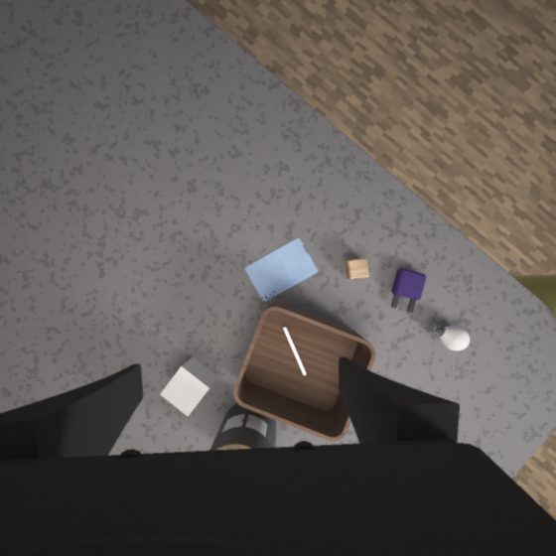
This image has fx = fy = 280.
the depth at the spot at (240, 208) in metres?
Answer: 0.391 m or so.
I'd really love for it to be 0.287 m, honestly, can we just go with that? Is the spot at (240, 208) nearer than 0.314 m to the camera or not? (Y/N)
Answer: N.
